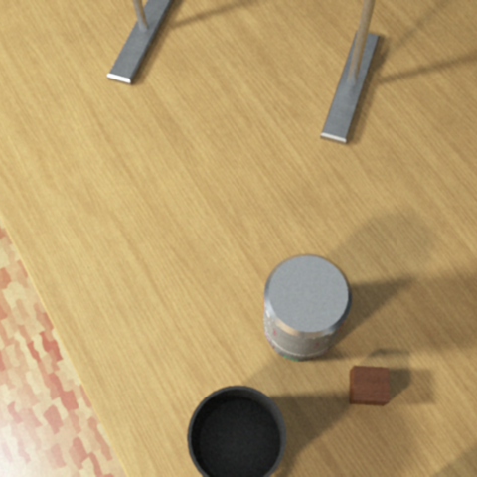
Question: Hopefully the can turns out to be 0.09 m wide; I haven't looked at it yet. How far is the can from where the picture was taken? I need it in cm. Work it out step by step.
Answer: Physical span ≈ 7.1 cm
Edges: (263, 307), (350, 307)
Apparent span = 350 − 263 = 87 px
Focal length ≈ 580 px
Depth = focal length × physical span ÷ apparent span = 580 × 7.1 ÷ 87 = 47.3 cm
